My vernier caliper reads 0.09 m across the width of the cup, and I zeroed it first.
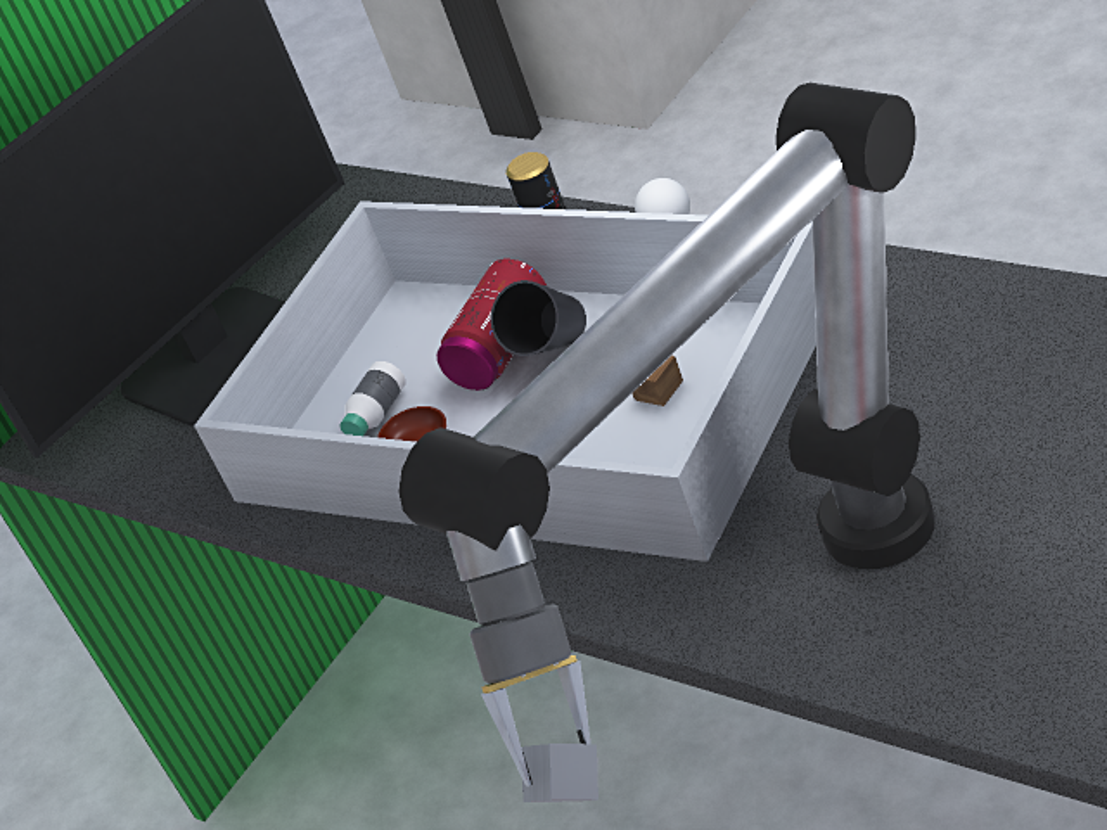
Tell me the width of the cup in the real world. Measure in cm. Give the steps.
Physical span ~ 9.0 cm (from the question)
So the width is 9.0 cm.
